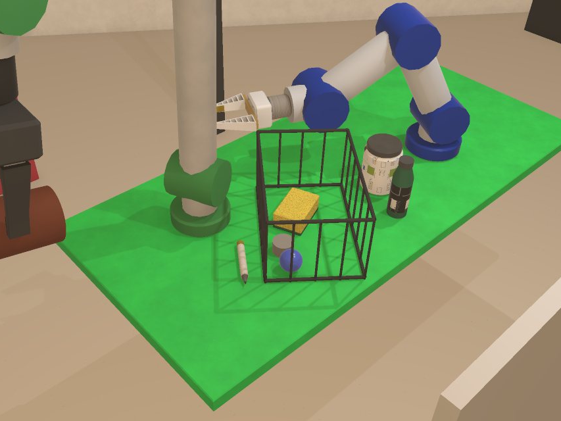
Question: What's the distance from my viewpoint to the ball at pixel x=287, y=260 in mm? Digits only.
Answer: 1161

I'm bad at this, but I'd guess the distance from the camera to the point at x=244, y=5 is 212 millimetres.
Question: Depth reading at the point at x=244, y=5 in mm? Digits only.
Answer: 4114

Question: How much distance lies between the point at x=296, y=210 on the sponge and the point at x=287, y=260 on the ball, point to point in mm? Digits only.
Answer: 144

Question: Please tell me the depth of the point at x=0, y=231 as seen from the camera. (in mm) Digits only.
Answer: 688

